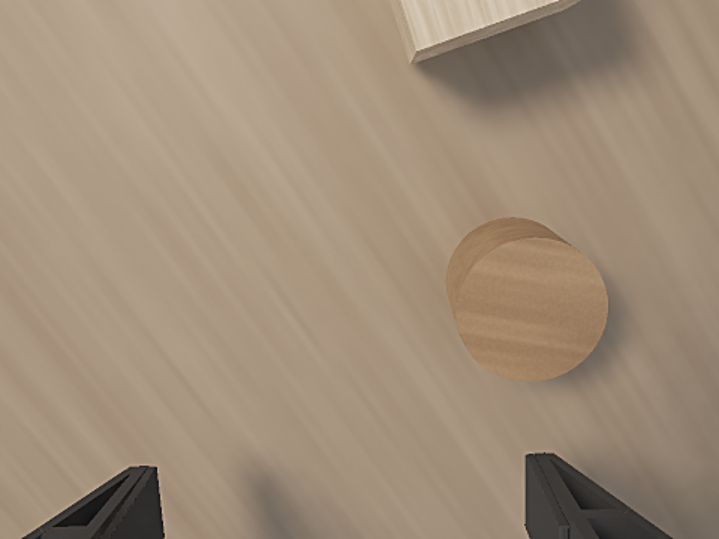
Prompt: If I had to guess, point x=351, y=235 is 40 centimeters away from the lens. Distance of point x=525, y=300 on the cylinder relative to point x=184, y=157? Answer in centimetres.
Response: Straight line: 9.2 centimeters.

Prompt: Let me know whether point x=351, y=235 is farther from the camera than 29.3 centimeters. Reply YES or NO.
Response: NO

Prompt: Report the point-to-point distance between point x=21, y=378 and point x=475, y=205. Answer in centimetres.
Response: It comes to 13.4 centimeters.

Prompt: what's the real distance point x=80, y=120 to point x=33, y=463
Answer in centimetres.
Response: Just about 10 centimeters.

